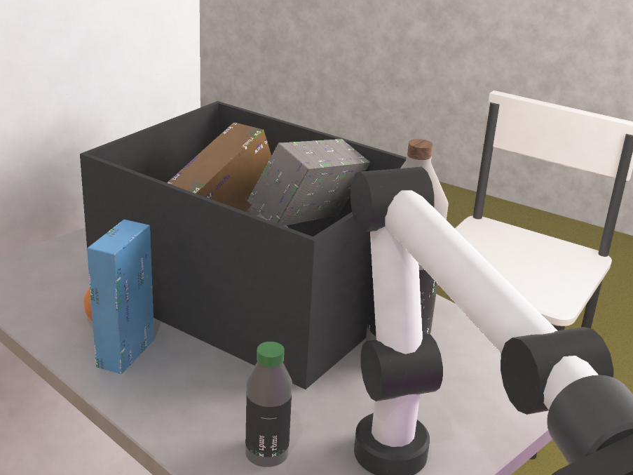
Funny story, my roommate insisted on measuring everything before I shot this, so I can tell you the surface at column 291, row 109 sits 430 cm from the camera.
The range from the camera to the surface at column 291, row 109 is 430 cm.
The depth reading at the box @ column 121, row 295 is 111.2 cm.
